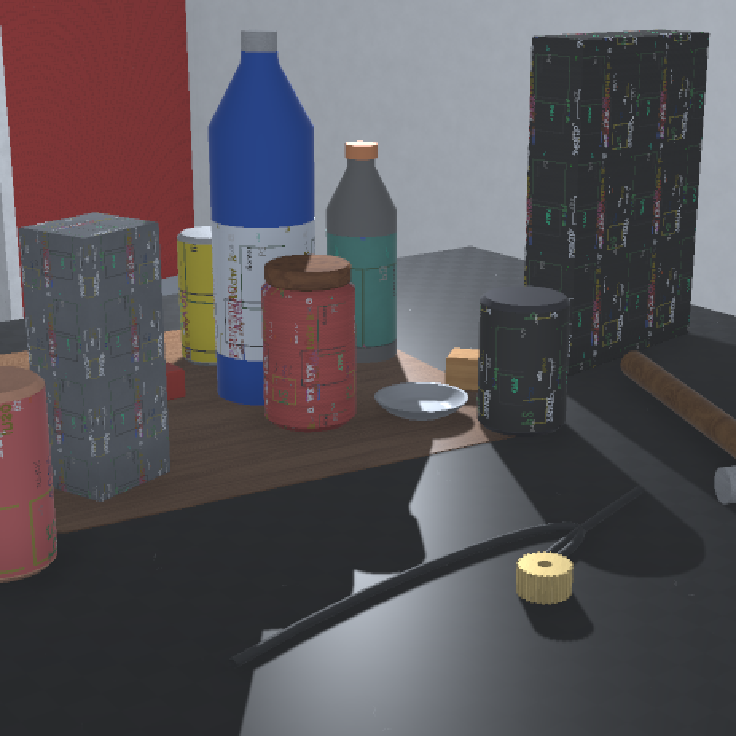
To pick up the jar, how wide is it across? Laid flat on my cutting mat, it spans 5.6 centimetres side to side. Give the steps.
True size = 5.6 cm (from the question)
No estimate is needed, so the answer is 5.6 cm.
